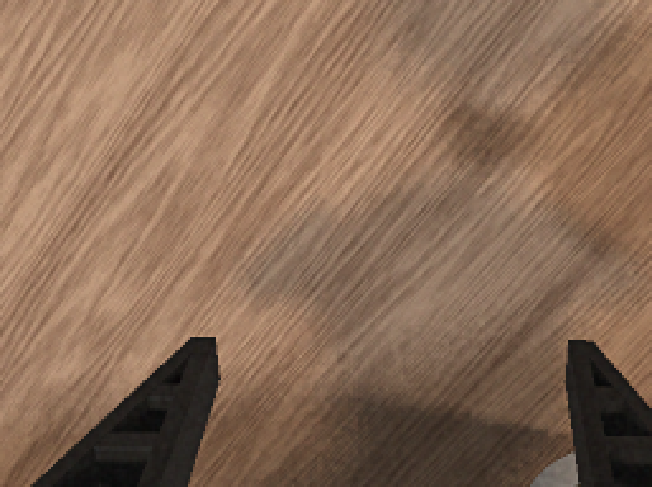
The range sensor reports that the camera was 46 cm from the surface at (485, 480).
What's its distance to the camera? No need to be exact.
46 cm
